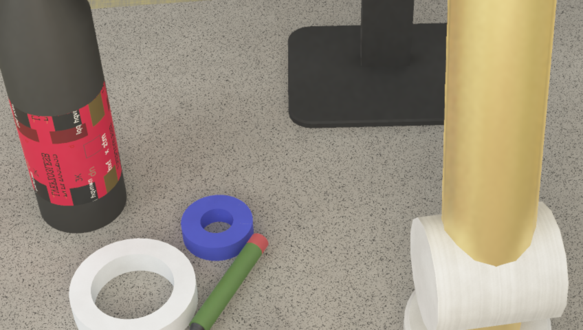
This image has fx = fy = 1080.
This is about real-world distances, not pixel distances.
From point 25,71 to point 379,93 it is 417 mm.
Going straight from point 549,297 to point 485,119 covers 171 mm.
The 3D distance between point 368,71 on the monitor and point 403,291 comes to 308 mm.
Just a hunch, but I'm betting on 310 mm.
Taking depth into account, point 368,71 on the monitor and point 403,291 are 308 mm apart.
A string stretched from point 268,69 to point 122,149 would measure 200 mm.
